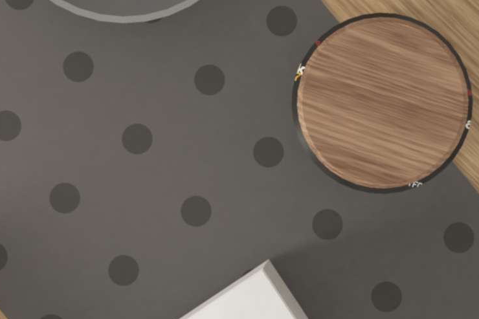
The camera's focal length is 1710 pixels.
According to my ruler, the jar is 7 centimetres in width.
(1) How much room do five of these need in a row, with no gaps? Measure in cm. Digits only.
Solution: 35
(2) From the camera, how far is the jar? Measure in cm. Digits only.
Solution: 66.4
